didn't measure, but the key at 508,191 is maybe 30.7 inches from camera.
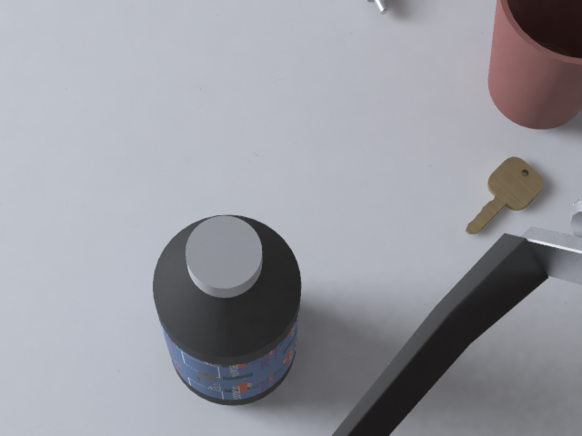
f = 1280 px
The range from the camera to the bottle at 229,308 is 20.4 inches.
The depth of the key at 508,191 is 26.3 inches.
